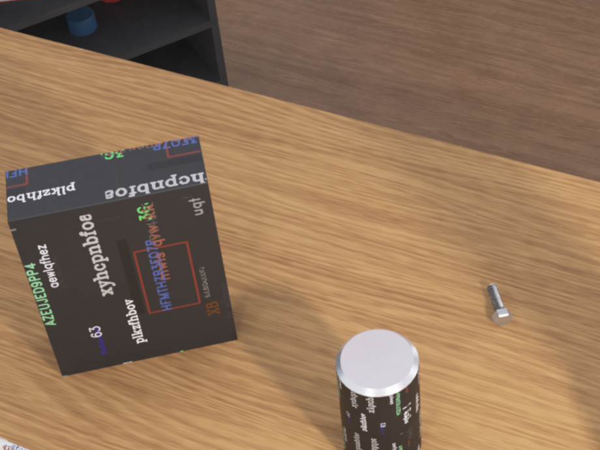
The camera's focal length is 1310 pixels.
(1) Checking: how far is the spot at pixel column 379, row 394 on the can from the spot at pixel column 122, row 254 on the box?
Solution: The Euclidean distance from the spot at pixel column 379, row 394 on the can to the spot at pixel column 122, row 254 on the box measures 25.1cm.
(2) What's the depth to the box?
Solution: The range from the camera to the box is 108.7cm.
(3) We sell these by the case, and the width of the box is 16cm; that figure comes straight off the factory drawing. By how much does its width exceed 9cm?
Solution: Going by the figure you gave, it's 7cm.
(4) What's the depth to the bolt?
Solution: The camera sees the bolt at a depth of 121.1cm.
